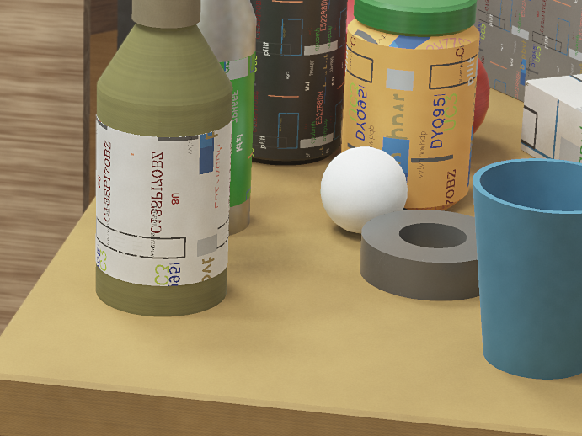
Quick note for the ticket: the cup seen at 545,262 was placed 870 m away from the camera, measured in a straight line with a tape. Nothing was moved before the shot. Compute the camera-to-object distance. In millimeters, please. I think there's been a mix-up: it looks like 867 millimetres, not 870 m.
